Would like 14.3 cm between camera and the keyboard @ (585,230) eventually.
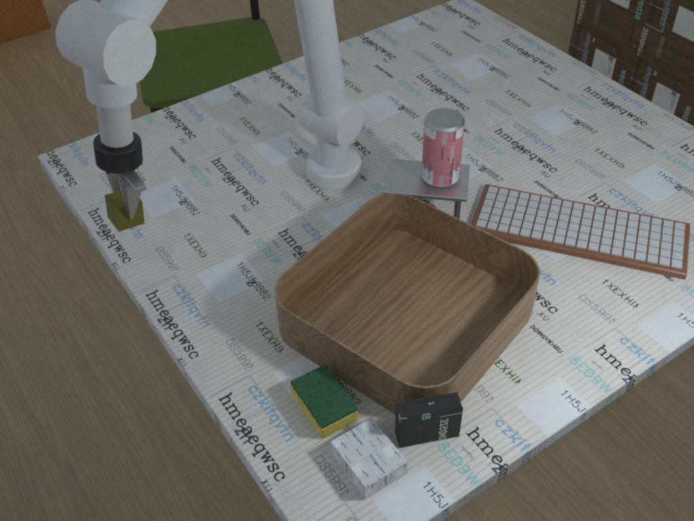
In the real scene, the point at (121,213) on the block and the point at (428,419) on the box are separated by 49.5 cm, point to point.
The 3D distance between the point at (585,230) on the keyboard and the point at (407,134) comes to 42.1 cm.
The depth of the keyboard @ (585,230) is 136.1 cm.
